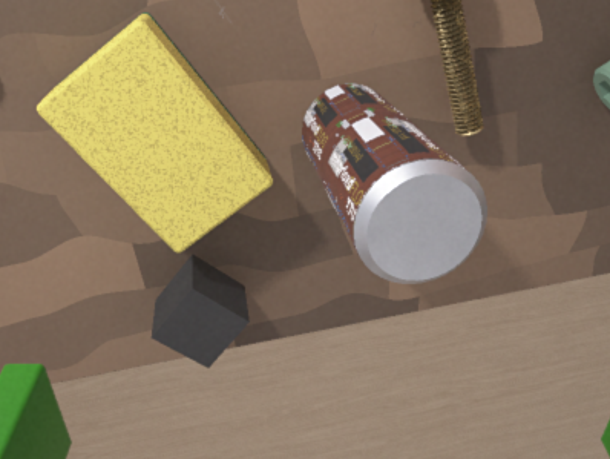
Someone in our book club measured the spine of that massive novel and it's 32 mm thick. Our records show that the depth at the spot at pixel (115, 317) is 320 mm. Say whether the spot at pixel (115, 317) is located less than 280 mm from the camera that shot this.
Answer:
No
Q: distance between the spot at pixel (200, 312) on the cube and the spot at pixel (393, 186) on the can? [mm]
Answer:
Straight line: 139 mm.
